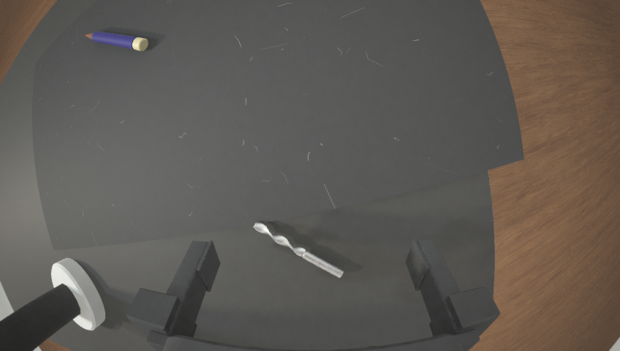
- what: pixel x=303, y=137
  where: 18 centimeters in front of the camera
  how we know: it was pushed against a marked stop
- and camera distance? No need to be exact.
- 18 centimeters
